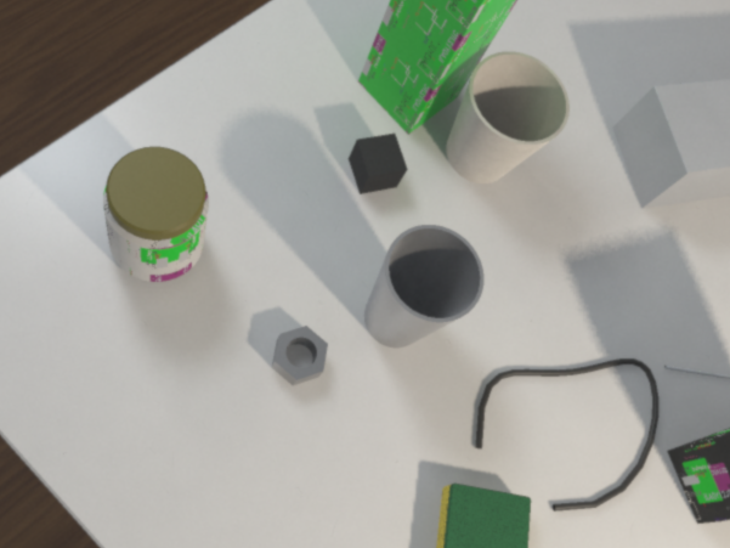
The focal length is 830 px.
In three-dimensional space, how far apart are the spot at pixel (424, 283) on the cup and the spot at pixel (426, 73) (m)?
About 0.172 metres.
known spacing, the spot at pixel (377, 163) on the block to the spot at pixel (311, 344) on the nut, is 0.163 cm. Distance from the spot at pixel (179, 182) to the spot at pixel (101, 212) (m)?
About 0.116 metres.
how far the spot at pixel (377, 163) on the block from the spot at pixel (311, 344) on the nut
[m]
Roughly 0.163 metres. The 0.163 cm figure must have the wrong number or unit.
